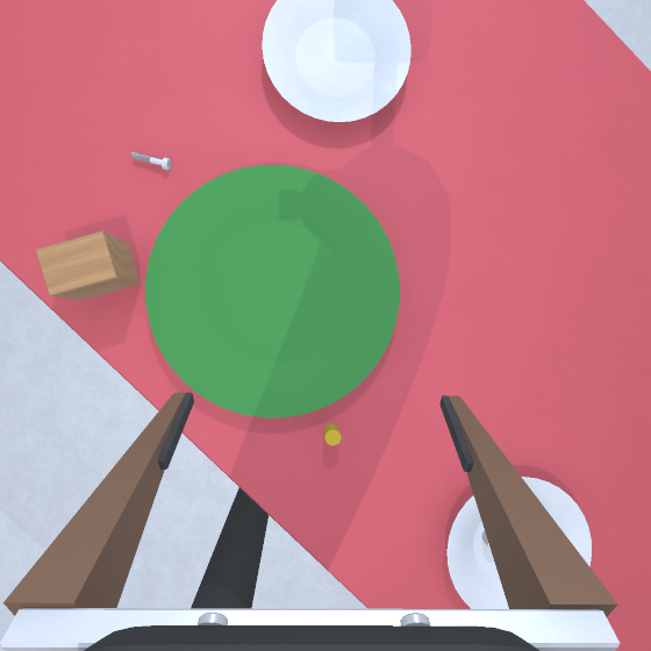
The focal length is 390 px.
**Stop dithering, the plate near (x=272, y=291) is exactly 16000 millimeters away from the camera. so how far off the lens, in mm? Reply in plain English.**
16000 millimeters can't be right. It looks like about 399 millimeters.

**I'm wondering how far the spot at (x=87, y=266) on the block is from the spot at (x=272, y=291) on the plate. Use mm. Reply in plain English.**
About 165 millimeters, straight-line.

